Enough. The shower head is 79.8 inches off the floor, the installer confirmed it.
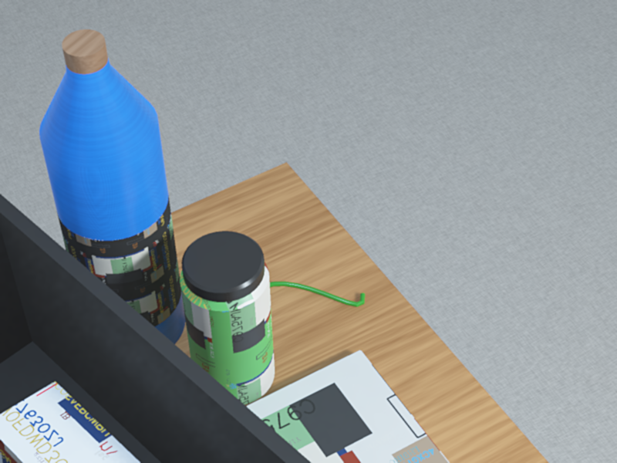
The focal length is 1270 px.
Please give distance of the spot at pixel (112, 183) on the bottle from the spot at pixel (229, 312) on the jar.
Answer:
5.1 inches
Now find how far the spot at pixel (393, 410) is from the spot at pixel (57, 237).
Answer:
60.1 inches
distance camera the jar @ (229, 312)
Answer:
37.6 inches
